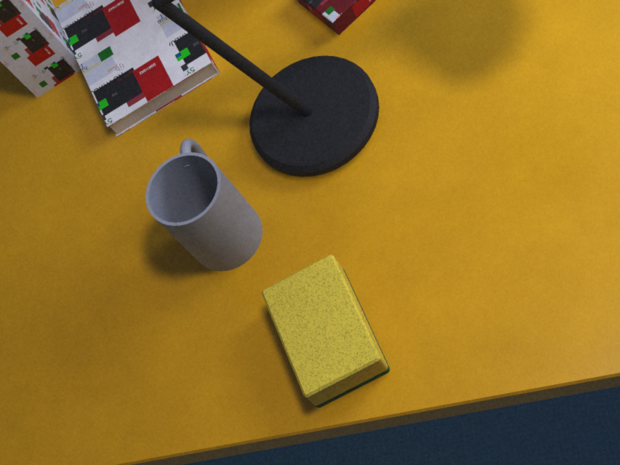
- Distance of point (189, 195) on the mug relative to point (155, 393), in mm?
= 185
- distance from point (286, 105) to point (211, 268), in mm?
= 174
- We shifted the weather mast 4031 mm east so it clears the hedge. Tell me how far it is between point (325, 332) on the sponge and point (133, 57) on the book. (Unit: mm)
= 397
